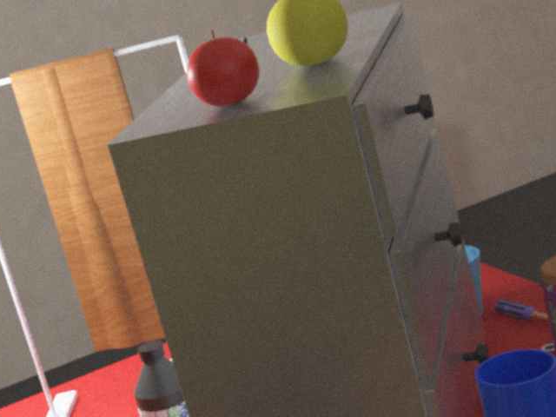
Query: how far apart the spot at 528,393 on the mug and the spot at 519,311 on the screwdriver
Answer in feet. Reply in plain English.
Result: Just about 1.4 feet.
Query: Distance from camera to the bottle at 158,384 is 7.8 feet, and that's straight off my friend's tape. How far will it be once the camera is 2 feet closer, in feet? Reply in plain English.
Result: It works out to 5.8 feet.
